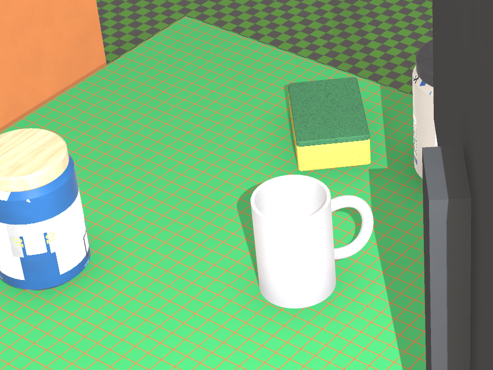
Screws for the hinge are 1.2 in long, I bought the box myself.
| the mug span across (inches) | 4 |
